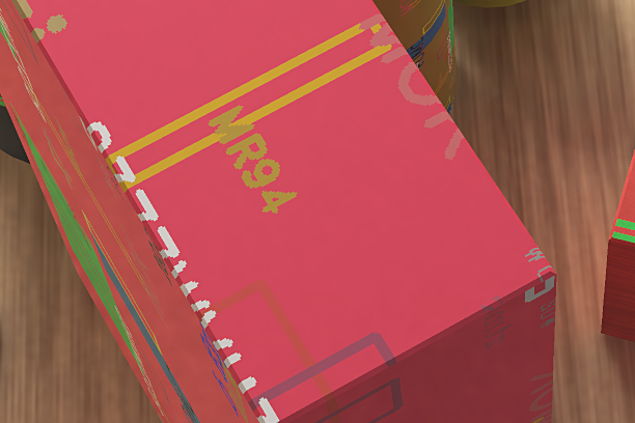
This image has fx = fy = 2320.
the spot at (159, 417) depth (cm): 72
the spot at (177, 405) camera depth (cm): 59
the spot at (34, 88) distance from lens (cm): 50
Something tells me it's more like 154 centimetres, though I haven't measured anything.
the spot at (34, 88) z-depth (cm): 50
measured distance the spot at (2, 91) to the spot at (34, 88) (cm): 12
